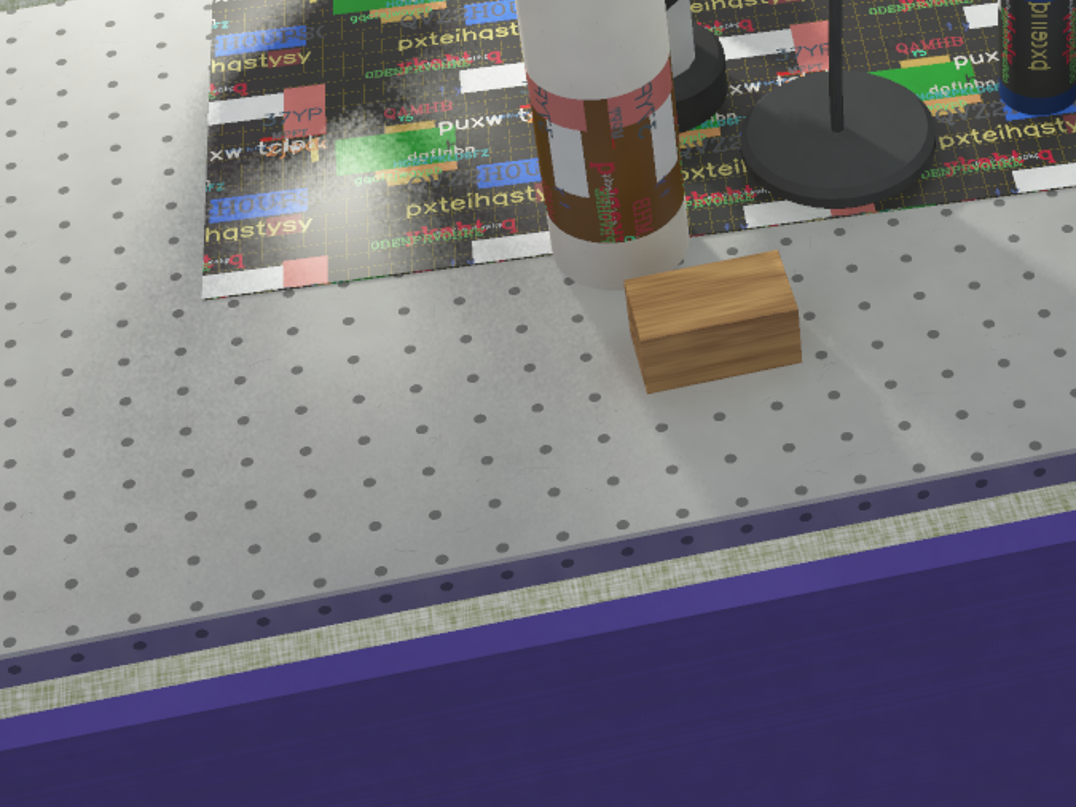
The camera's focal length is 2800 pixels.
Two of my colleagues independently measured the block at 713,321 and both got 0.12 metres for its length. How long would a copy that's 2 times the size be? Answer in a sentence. That would be 0.24 metres.
